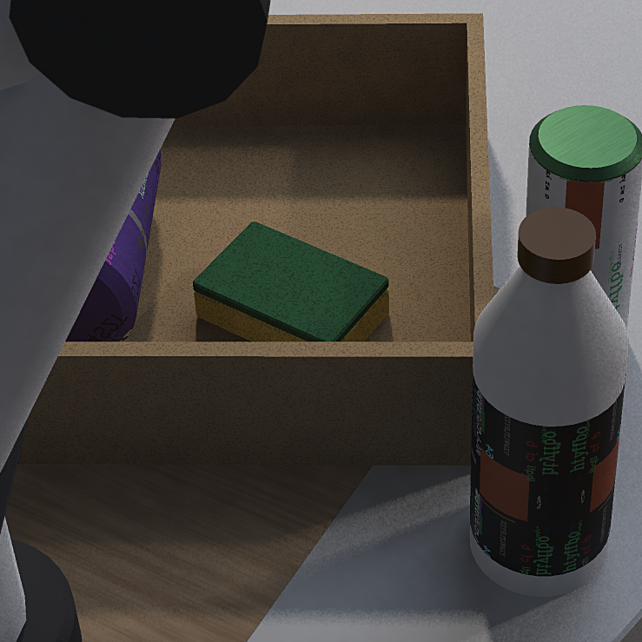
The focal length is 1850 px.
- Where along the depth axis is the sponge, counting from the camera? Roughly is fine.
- 37 inches.
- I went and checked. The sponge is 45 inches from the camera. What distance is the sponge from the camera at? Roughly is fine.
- 45 inches.
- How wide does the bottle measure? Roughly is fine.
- 3 inches.
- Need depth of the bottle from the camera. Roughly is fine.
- 36 inches.
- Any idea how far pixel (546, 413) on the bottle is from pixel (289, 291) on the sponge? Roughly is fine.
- 11 inches.
